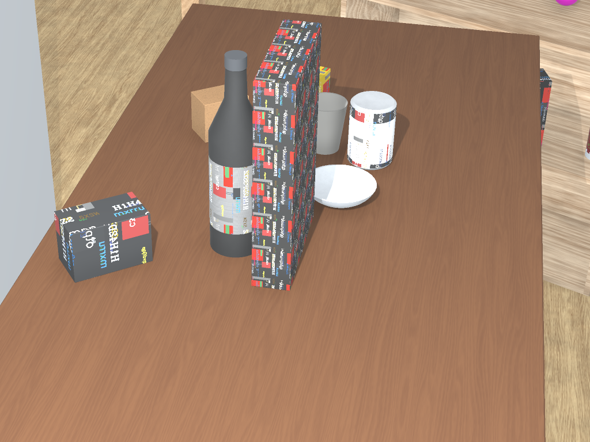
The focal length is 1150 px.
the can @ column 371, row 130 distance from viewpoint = 6 ft.
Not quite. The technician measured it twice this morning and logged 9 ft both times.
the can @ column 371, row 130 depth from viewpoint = 9 ft.
